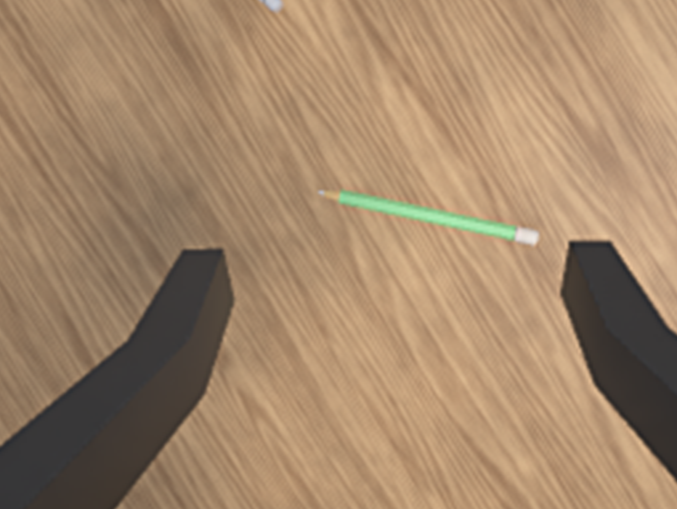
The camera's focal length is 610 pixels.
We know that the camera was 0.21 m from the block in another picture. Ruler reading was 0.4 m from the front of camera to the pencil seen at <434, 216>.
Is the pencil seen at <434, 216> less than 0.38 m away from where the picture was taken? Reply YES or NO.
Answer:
NO
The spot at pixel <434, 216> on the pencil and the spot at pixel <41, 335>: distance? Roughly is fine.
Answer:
Roughly 0.32 m
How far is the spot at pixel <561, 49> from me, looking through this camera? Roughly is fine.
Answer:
Roughly 0.37 m
